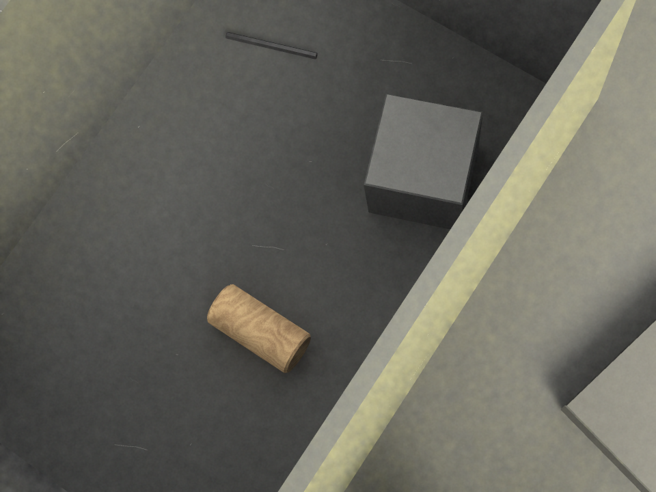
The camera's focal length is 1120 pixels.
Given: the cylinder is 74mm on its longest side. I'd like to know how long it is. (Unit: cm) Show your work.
Physical span ≈ 7.4 cm (from the question)
So the length is 7.4 cm.
